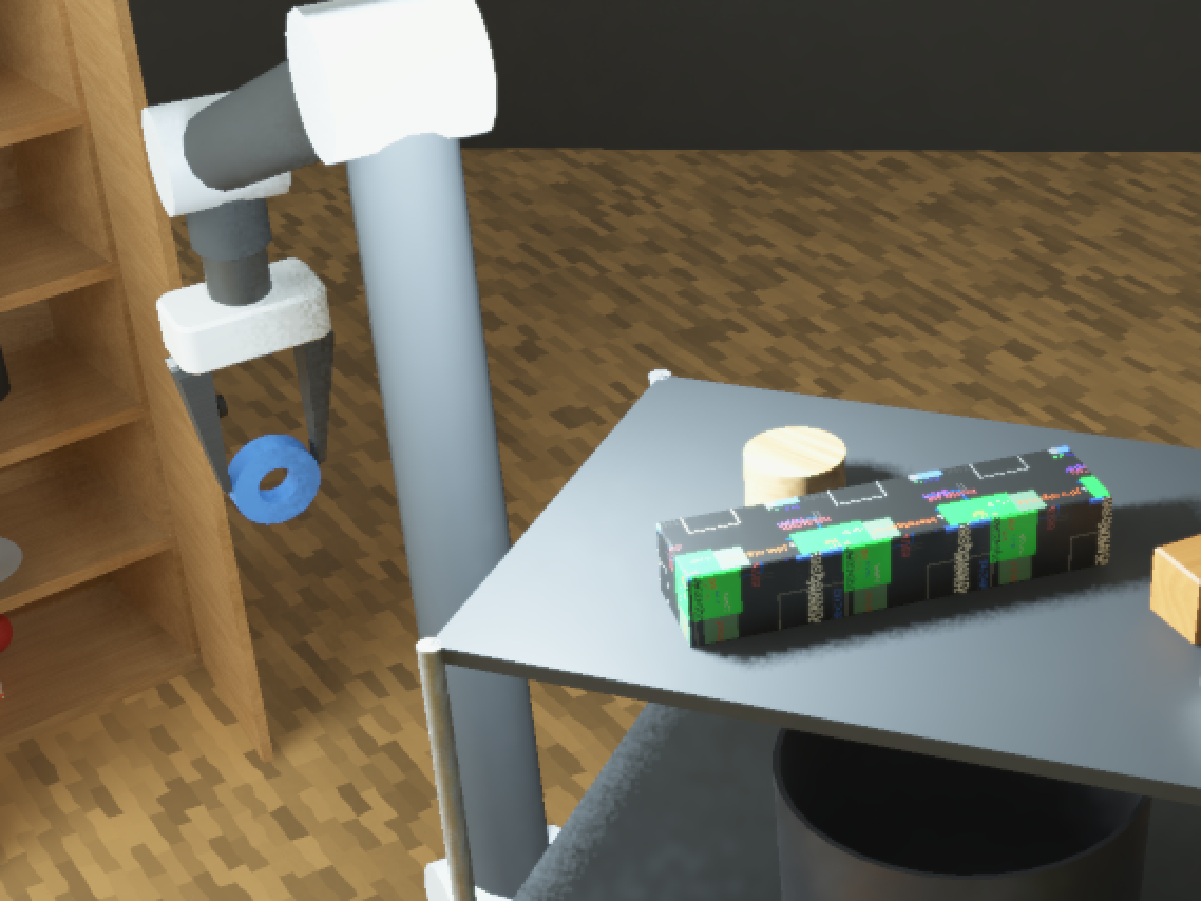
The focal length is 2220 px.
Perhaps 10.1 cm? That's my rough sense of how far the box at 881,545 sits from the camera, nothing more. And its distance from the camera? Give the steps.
Real size: about 19.6 cm
Endpoints: (661, 587), (1111, 503)
Size in pixels = sqrt((1111 - 661)^2 + (587 - 503)^2) = 458 px
Distance from the camera = focal length * real size / size in pixels = 2220 * 19.6 / 458 = 95.0 cm
